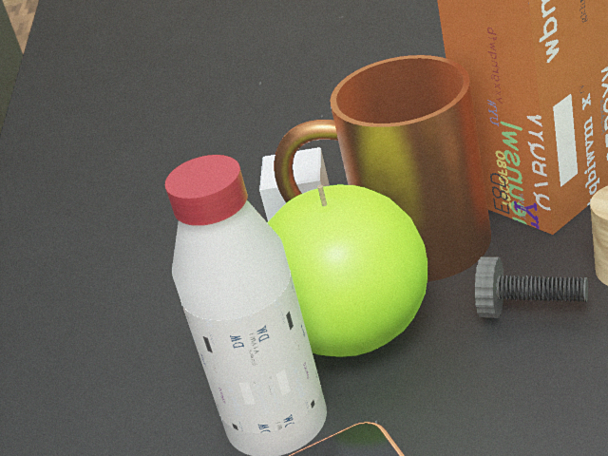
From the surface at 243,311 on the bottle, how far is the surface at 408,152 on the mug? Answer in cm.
Approx. 12.8 cm
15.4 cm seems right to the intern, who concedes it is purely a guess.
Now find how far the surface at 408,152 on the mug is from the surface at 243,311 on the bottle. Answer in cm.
Approx. 12.8 cm
